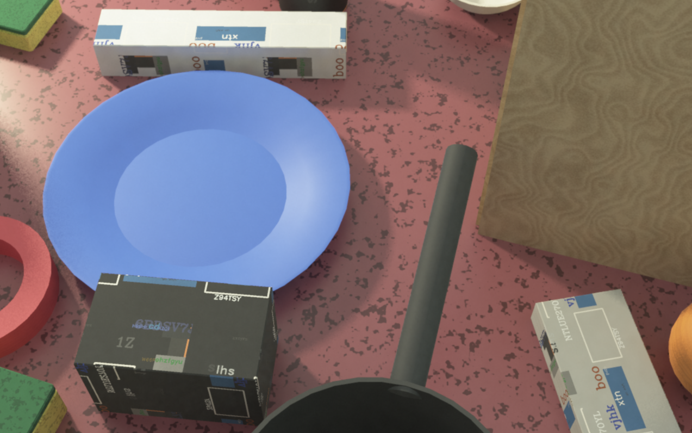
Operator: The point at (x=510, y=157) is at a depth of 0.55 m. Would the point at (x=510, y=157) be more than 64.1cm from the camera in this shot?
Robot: No.
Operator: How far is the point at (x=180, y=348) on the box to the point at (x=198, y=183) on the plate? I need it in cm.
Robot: 17.2cm.
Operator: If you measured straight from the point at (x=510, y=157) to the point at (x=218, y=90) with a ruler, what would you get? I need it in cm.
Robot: 24cm.
